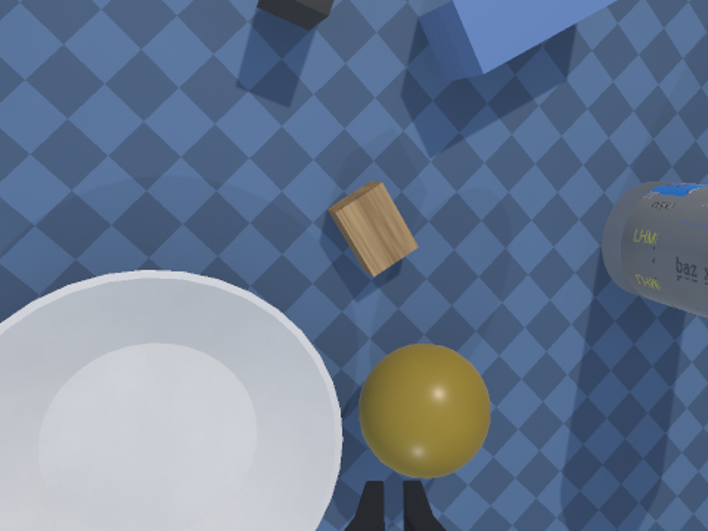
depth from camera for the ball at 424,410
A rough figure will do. around 0.26 meters
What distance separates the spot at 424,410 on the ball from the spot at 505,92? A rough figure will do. around 0.15 meters
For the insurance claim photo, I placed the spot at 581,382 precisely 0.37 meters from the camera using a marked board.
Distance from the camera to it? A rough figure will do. 0.37 meters
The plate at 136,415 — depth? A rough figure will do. around 0.3 meters
